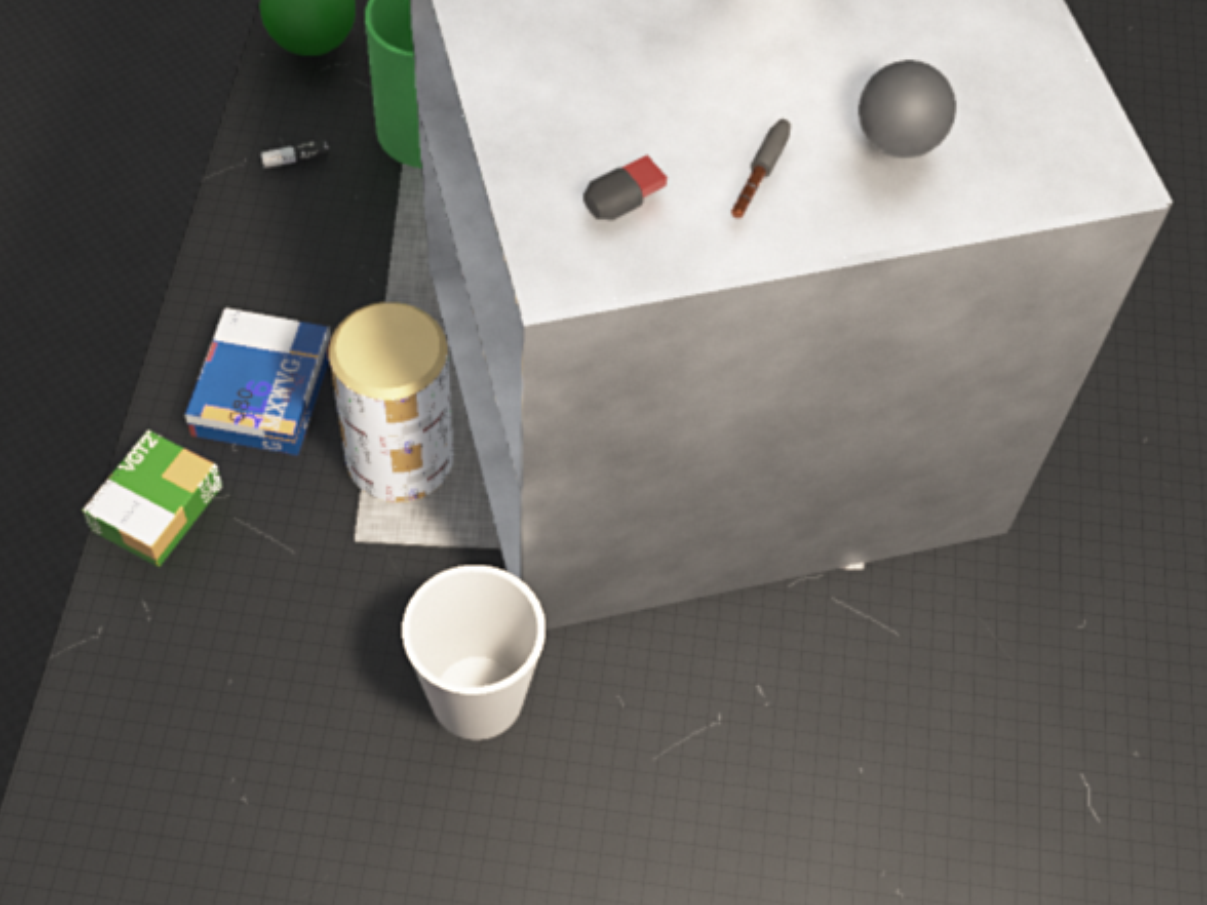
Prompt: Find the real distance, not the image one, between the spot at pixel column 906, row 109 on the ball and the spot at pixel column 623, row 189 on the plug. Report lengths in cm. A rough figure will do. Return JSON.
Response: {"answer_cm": 13}

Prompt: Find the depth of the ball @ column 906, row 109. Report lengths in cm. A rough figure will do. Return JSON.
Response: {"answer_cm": 78}

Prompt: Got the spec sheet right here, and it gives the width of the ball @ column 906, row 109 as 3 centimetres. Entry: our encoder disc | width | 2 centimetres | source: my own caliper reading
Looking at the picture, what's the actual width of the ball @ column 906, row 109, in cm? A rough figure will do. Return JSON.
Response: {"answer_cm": 3}

